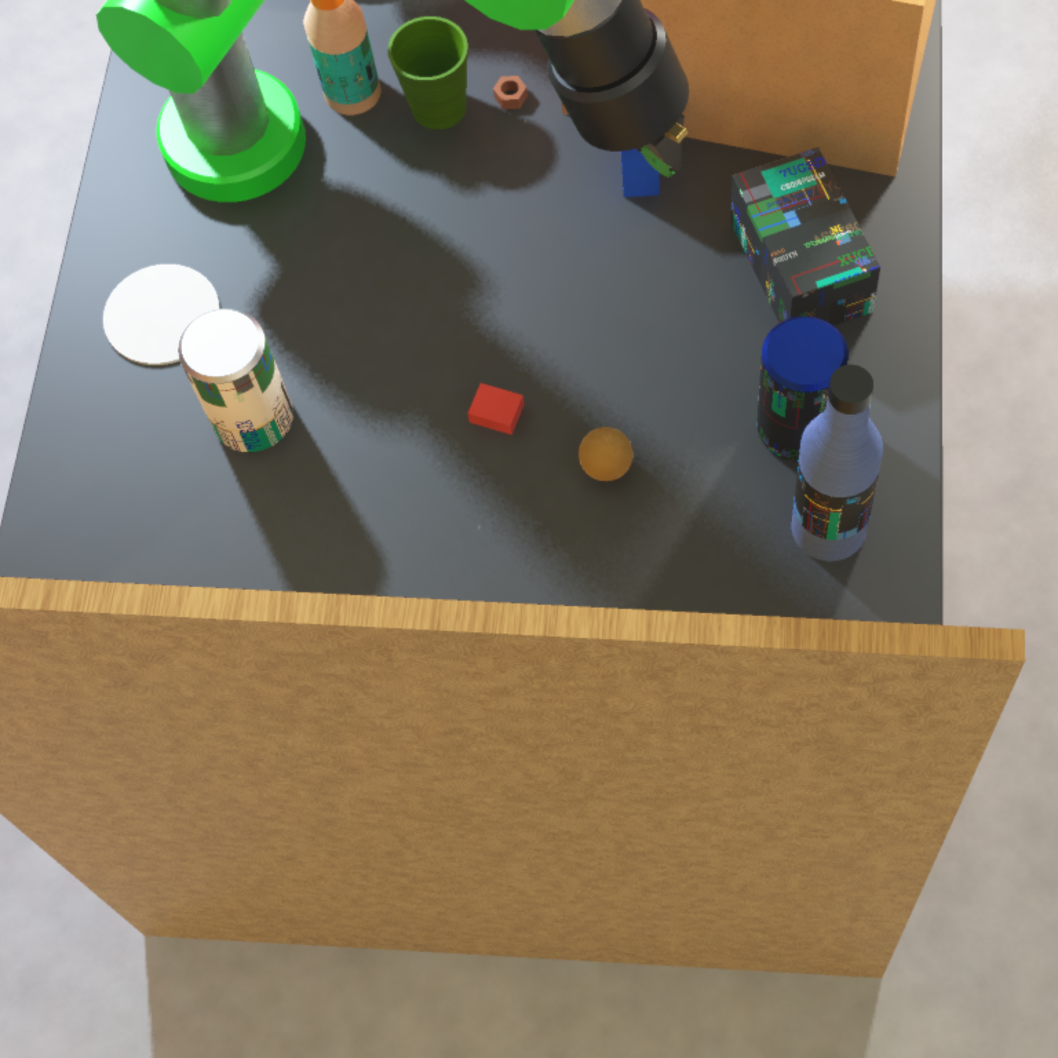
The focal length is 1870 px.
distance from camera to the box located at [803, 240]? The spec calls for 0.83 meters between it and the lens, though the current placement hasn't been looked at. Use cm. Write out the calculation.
True size ≈ 9.5 cm
Endpoints: (752, 267), (854, 218)
Size in the image = √((854 − 752)² + (267 − 218)²) = 113 px
Distance from the camera = focal length × true size ÷ size in the image = 1870 × 9.5 ÷ 113 = 157.2 cm
